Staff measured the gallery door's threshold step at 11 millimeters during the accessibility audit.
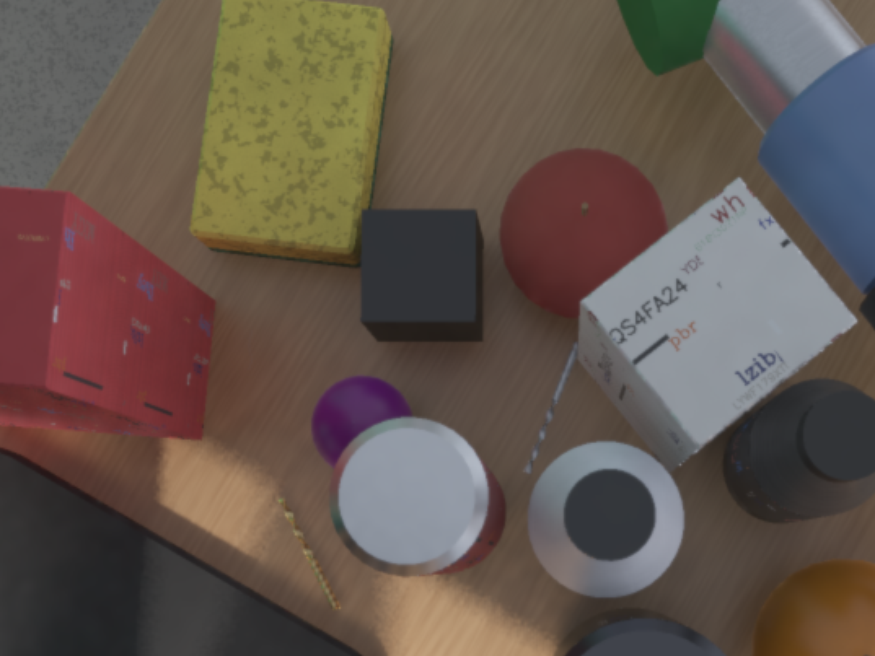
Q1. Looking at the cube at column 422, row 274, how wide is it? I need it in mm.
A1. 49

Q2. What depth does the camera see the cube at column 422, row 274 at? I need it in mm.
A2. 505

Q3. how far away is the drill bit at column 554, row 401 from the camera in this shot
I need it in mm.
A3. 545

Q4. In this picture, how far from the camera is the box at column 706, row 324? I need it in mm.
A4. 428

